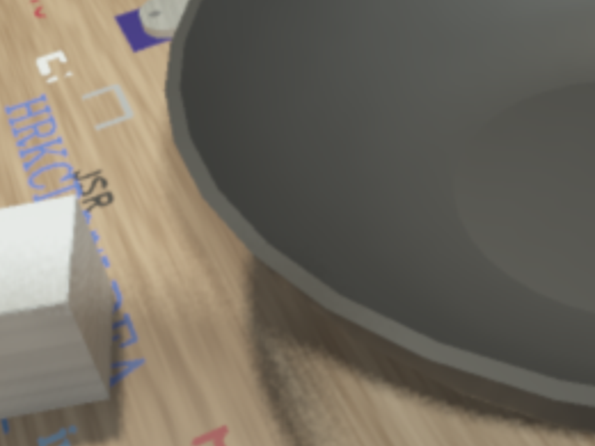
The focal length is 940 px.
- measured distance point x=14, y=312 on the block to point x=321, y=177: 2.8 in
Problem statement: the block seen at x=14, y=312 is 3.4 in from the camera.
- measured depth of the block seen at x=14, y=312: 3.4 in
